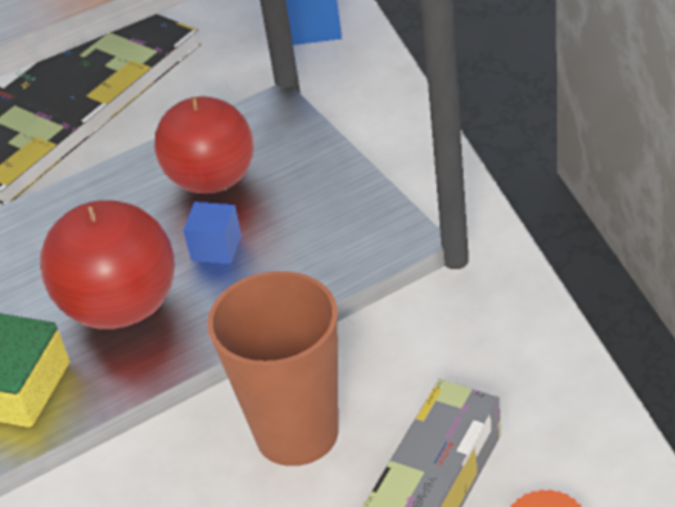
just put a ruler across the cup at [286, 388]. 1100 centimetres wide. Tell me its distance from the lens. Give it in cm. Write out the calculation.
1100 centimetres can't be right, so I'll go by the picture.
Real size: about 6.5 cm
Endpoints: (224, 369), (337, 369)
Size in the image = 337 - 224 = 113 px
Focal length: about 1520 px
Depth = focal length * real size / size in the image = 1520 * 6.5 / 113 = 87.4 cm
